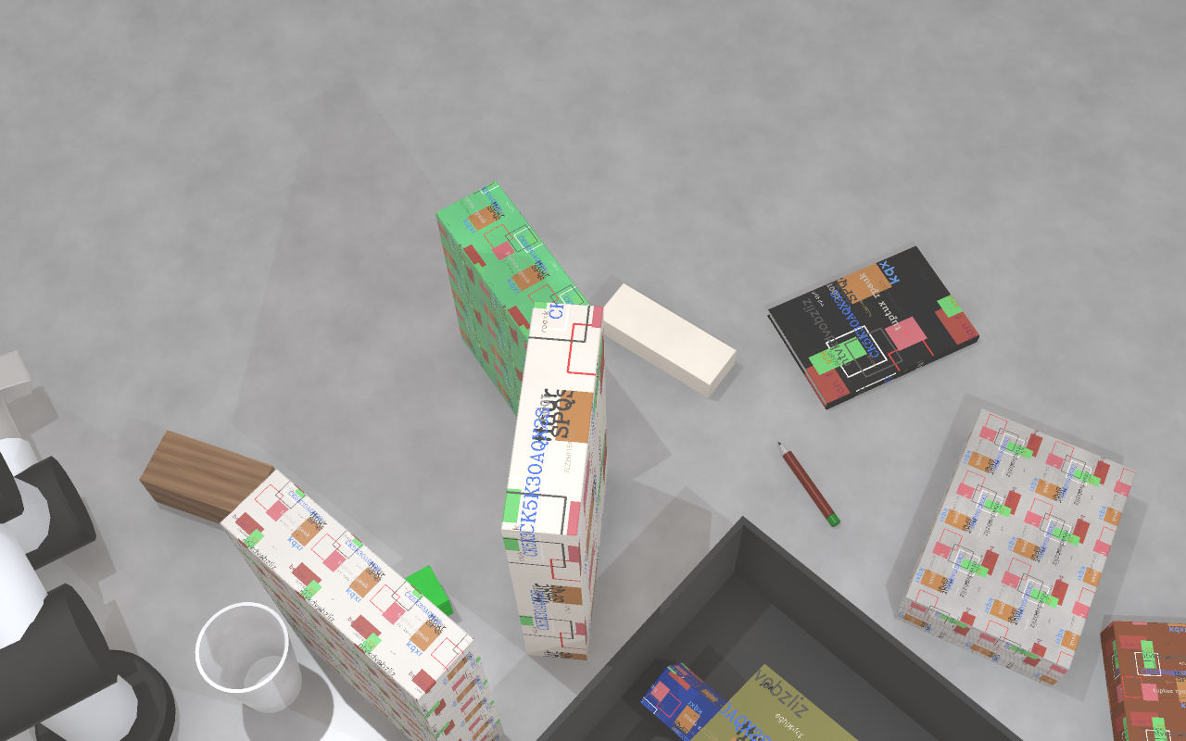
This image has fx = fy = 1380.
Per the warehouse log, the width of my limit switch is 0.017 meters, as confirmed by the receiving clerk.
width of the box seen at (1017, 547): 0.15 meters
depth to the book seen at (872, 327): 1.37 meters
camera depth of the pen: 1.29 meters
